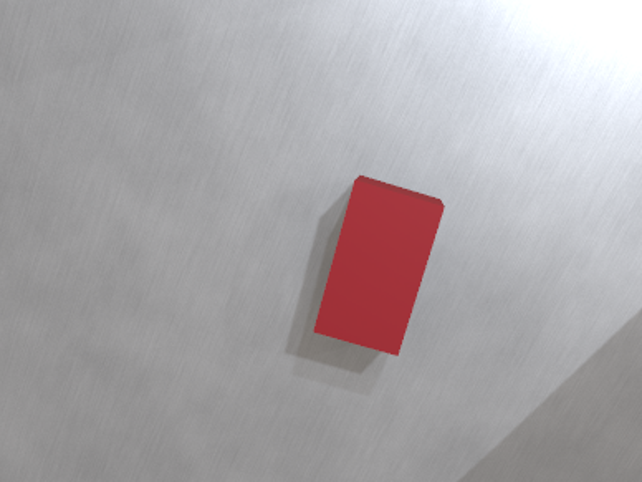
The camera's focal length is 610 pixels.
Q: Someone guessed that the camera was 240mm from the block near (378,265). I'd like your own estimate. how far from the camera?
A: Close to 194mm.
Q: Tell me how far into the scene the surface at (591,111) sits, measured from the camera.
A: About 199mm.
